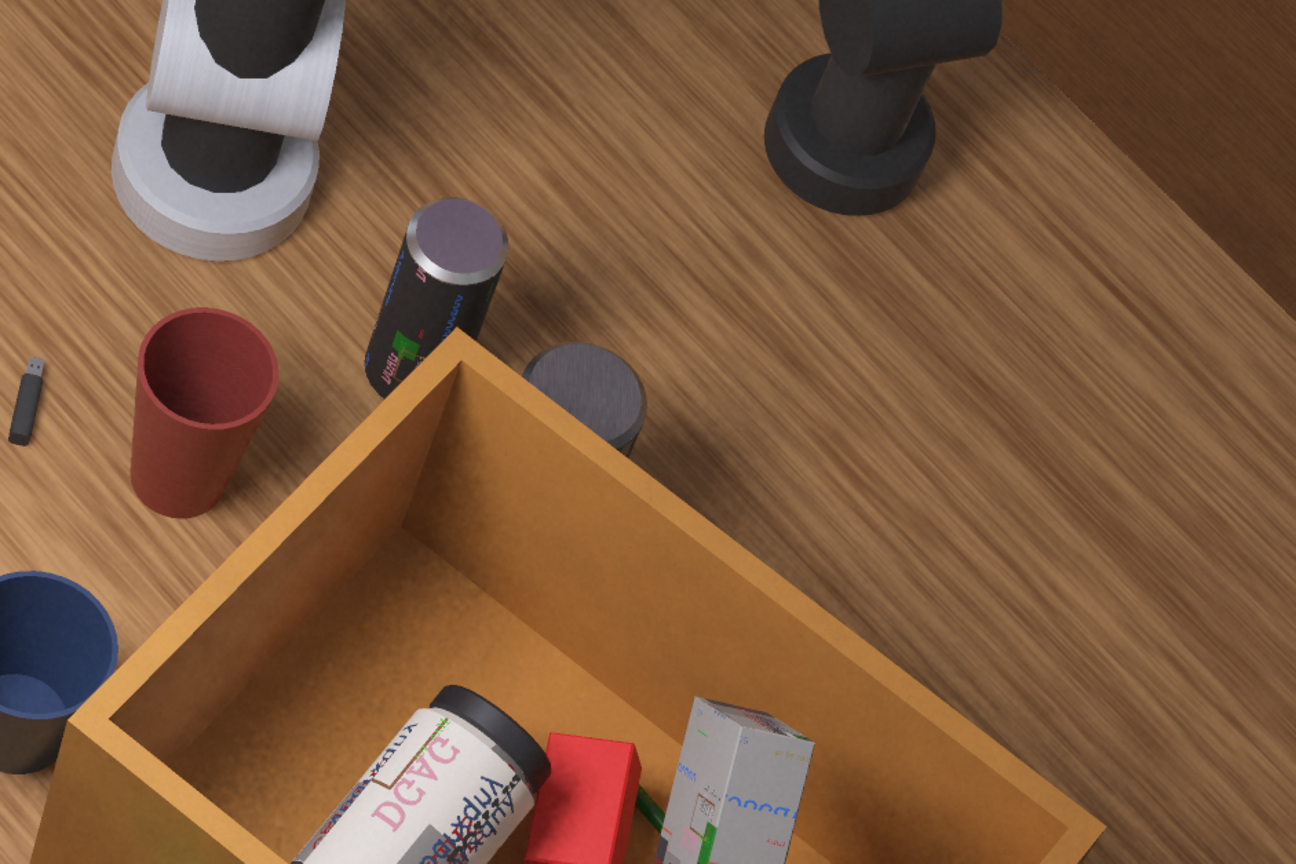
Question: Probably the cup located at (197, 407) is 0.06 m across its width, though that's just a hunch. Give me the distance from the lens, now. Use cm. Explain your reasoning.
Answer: Physical span ≈ 6.3 cm
Opposite edges: (135, 408), (260, 417)
Span in the image = sqrt((260 - 135)^2 + (417 - 408)^2) = 125 px
Focal length ≈ 4880 px
Depth = focal length * physical span / span in the image = 4880 * 6.3 / 125 = 246.0 cm
